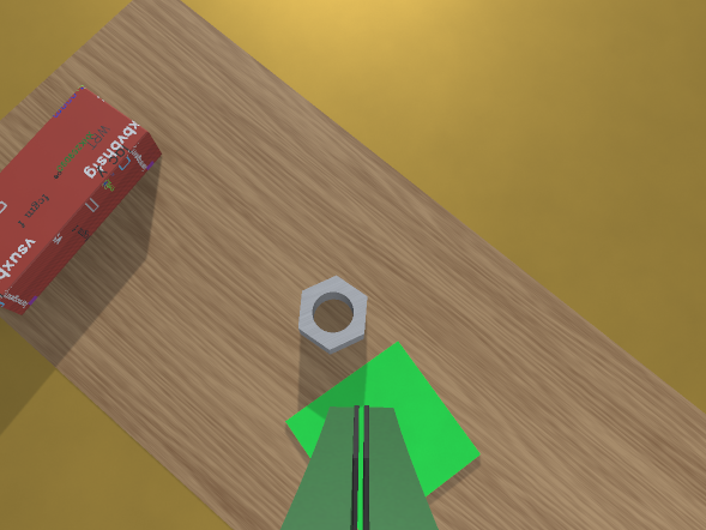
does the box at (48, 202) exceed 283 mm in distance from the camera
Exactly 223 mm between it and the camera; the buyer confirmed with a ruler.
No

